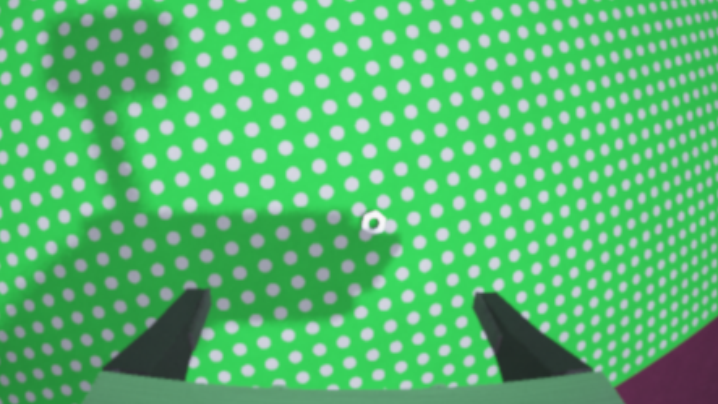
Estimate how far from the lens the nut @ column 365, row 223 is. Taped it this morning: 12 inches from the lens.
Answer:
12 inches
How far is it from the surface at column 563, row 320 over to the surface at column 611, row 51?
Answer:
About 8.7 inches
